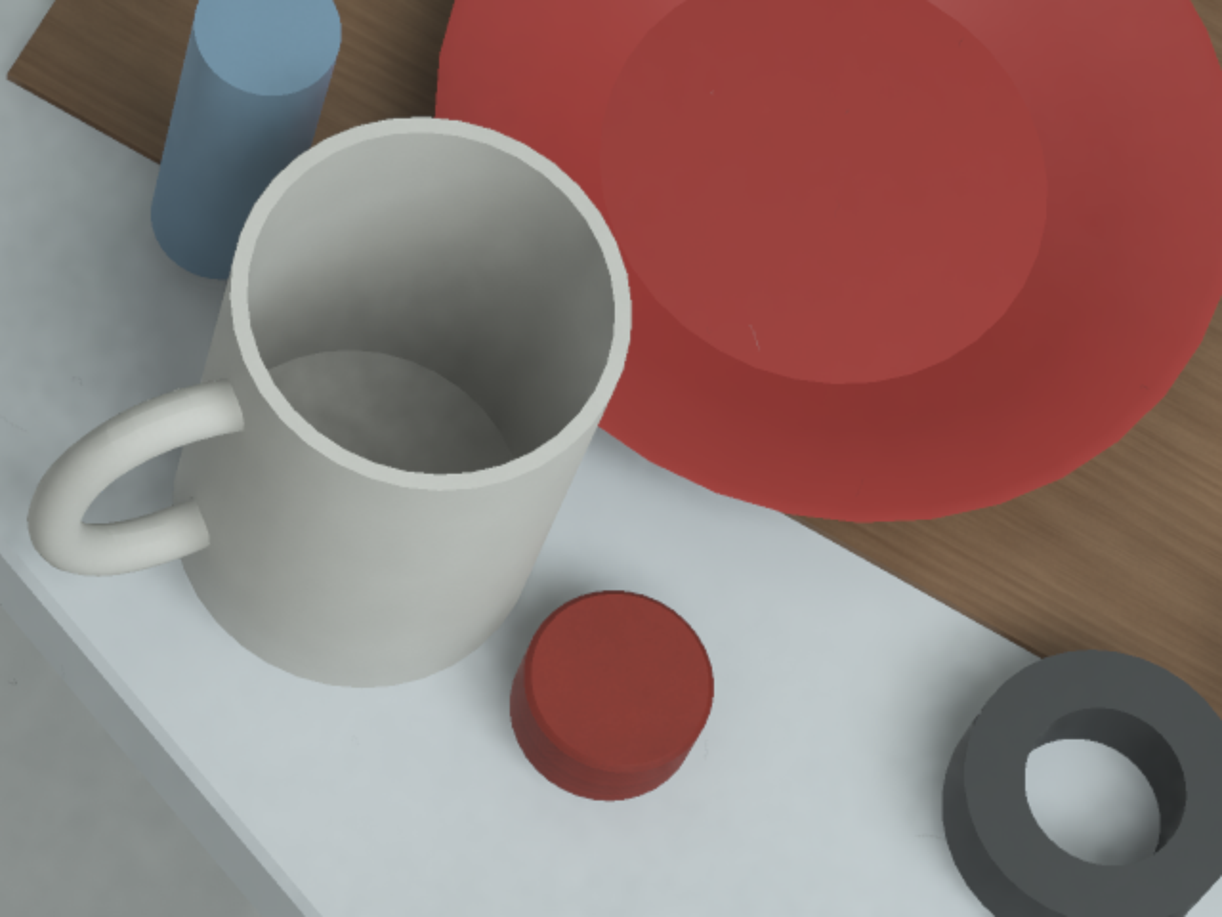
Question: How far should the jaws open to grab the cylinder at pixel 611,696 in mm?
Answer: 37 mm

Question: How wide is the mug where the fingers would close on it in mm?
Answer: 71 mm

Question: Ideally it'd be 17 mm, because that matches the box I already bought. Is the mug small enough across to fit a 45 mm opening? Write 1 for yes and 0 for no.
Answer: 0

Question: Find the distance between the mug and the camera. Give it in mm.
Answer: 1074 mm

